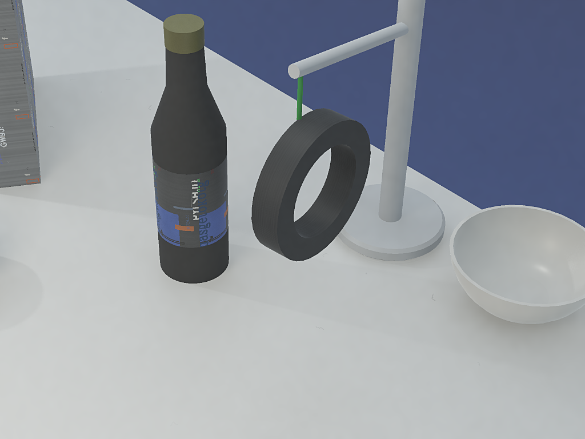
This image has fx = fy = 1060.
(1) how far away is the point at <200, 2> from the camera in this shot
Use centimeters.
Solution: 295.5 cm.
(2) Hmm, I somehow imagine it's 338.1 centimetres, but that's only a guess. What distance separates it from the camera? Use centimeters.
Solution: 295.5 cm.
